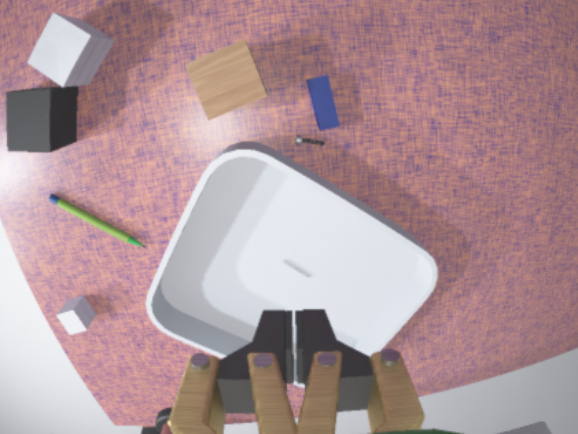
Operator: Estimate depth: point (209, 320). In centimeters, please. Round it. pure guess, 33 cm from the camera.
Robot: That's 41 cm.
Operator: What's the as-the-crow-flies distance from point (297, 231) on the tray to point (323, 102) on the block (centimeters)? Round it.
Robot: Close to 14 cm.
